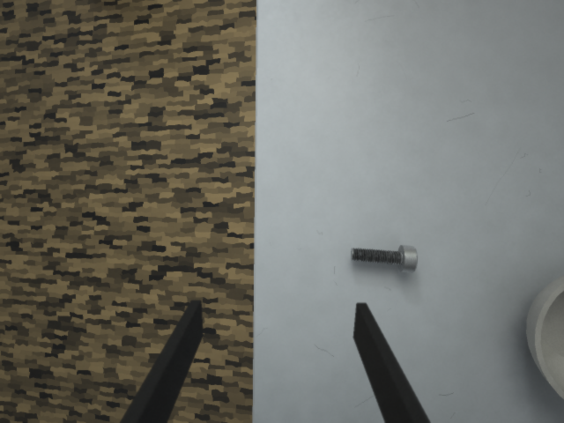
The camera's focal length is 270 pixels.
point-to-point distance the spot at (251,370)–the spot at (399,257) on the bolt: 0.836 m
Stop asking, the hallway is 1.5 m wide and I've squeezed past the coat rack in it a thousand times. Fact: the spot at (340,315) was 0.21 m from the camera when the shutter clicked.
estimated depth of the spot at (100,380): 0.958 m
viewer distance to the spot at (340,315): 0.21 m
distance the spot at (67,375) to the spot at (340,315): 1.243 m
